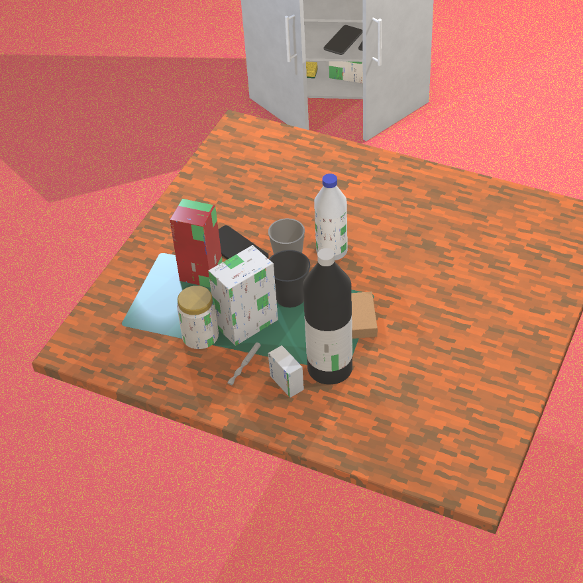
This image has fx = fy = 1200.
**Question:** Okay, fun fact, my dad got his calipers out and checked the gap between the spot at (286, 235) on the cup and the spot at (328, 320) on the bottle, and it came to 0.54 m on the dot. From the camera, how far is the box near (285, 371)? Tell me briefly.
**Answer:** 3.06 m.

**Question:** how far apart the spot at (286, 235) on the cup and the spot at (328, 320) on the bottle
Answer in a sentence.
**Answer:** I get 0.54 m.

